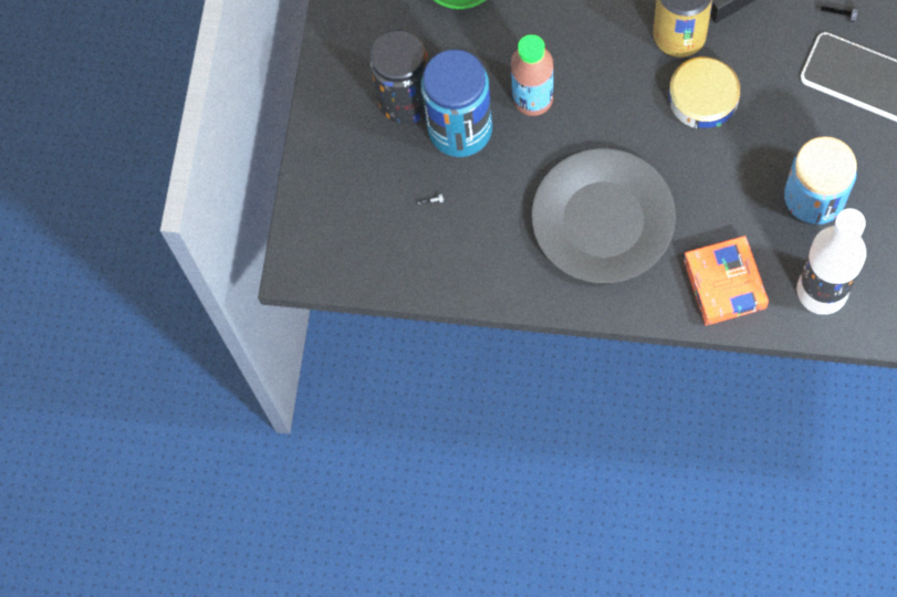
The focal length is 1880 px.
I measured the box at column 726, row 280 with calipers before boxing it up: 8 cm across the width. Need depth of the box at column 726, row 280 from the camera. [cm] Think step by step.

True size: about 8.0 cm (given)
Opposite edges: (695, 290), (757, 269)
Size in pixels = sqrt((757 - 695)^2 + (290 - 269)^2) = 65 px
Depth = focal length * true size / size in pixels = 1880 * 8.0 / 65 = 231.4 cm
